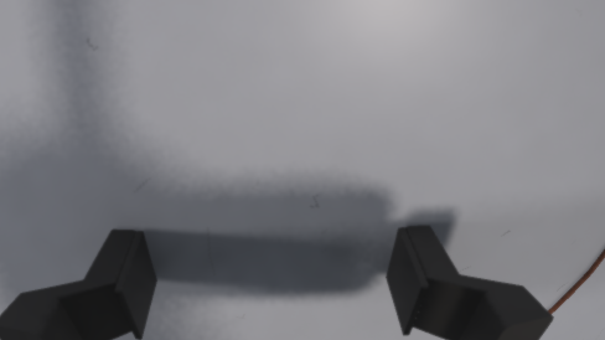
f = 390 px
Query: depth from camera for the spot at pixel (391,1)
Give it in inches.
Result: 3.4 in.
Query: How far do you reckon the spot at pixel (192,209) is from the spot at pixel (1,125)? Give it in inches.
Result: 2.6 in.
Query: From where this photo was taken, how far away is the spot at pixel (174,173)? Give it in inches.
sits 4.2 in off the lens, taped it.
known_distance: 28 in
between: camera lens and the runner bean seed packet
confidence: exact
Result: 4.2 in.
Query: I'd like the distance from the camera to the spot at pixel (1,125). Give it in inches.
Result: 3.6 in.
